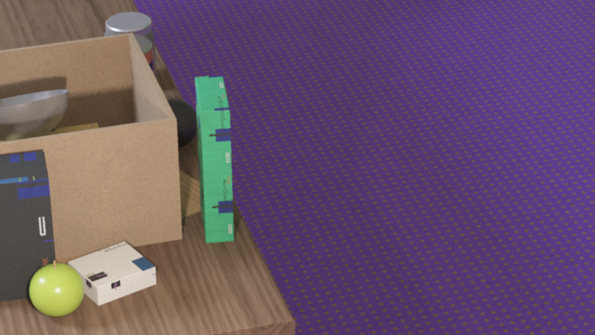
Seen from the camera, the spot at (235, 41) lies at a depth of 4.47m.
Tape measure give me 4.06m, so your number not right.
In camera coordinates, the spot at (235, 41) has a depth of 4.06m.
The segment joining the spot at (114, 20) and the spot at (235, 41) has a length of 1.68m.
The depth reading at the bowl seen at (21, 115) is 2.06m.
